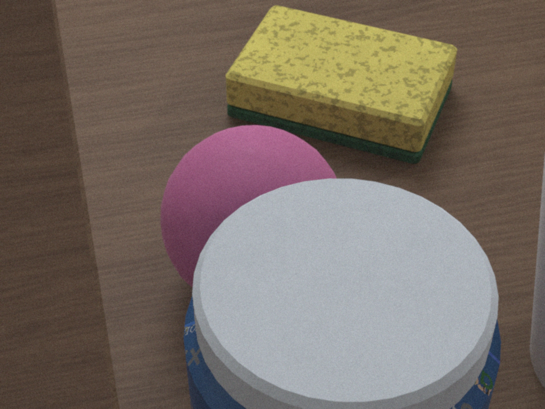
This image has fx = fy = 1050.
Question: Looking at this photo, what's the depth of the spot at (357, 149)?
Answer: 45.2 cm

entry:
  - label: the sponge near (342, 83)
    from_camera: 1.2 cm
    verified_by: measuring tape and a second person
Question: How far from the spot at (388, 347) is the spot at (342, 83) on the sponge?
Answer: 21.6 cm

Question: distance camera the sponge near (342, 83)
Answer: That 1.2 cm doesn't fit this picture. I'd estimate 44.6 cm.

